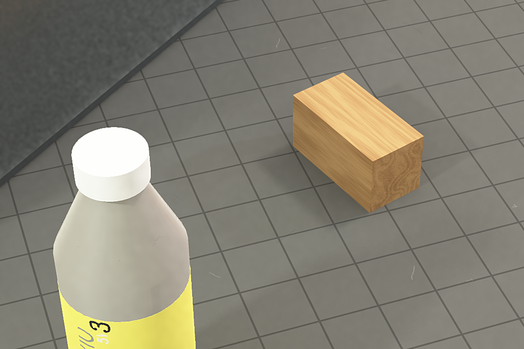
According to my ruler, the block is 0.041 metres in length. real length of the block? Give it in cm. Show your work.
Real size = 4.1 cm (your figure)
Answer: 4.1 cm
